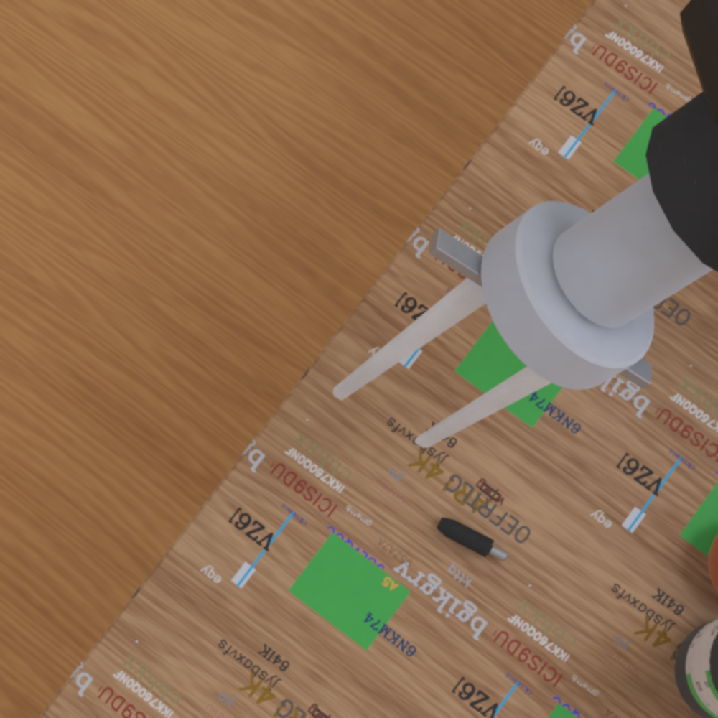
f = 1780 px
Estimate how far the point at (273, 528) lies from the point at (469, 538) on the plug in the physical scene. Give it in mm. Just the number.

115

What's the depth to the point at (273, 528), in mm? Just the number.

1043

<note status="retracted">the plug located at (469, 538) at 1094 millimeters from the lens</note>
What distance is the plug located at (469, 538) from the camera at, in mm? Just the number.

1028

